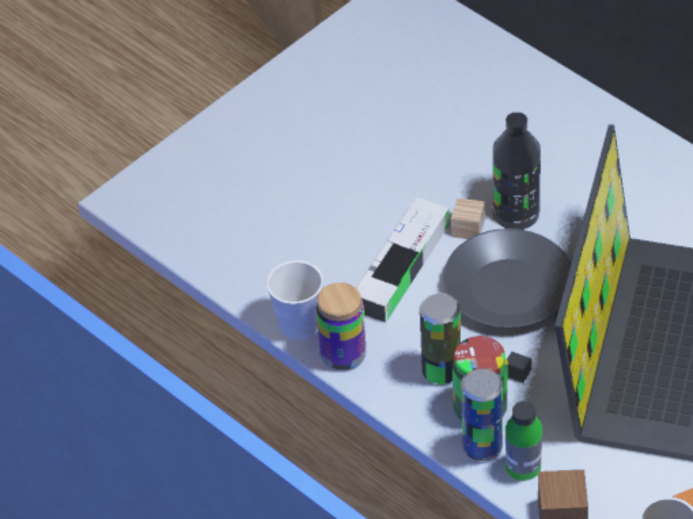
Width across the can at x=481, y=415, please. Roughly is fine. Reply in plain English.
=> It measures about 5 centimeters.
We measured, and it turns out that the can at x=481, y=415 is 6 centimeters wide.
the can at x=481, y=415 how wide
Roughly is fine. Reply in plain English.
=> The answer is 6 centimeters.
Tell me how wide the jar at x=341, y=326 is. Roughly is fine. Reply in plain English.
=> 7 centimeters
